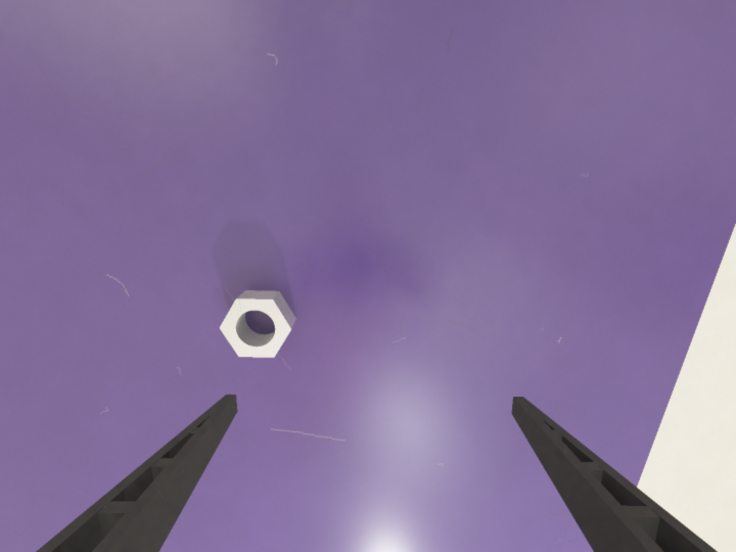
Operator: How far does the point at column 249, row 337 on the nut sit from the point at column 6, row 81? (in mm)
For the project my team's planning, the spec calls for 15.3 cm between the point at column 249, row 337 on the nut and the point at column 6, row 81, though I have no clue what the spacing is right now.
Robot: 169 mm
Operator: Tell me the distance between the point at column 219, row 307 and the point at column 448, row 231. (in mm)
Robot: 135 mm
